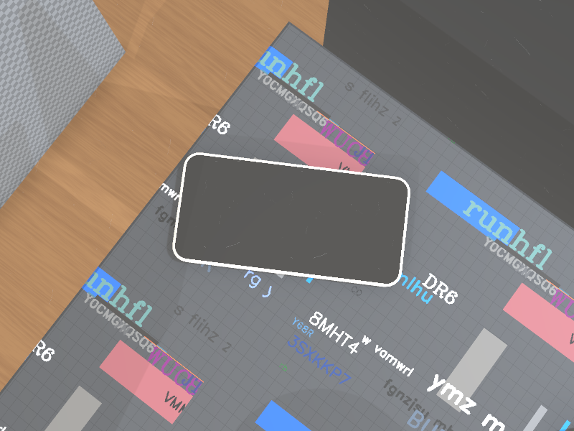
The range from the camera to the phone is 21.2 inches.
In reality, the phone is 3 inches wide.
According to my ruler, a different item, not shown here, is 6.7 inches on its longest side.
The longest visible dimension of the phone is 6.2 inches.
